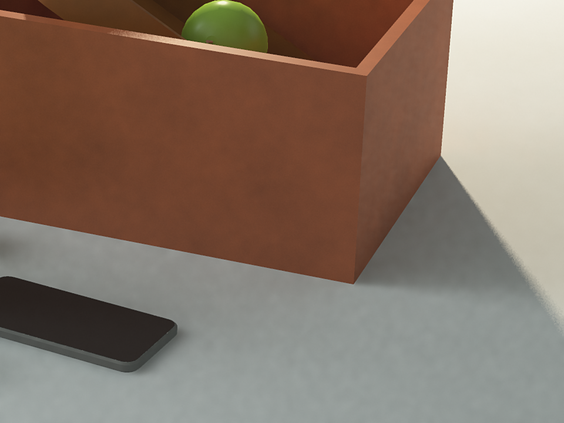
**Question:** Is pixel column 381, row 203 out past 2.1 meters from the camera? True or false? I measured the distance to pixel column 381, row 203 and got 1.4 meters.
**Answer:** false

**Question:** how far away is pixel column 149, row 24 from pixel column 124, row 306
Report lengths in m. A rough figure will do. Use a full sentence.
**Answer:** The straight-line distance between pixel column 124, row 306 and pixel column 149, row 24 is 0.2 meters.

